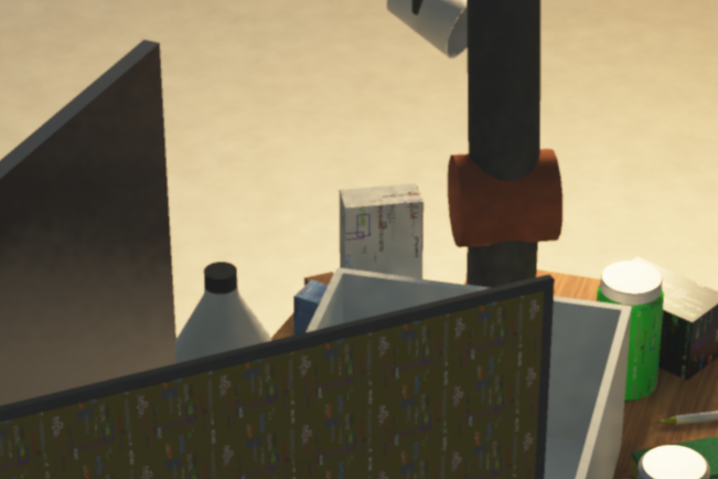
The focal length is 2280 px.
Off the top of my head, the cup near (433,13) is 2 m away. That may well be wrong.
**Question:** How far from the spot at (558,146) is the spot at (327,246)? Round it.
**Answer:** About 0.6 m.

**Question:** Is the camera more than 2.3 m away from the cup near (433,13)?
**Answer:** Yes.

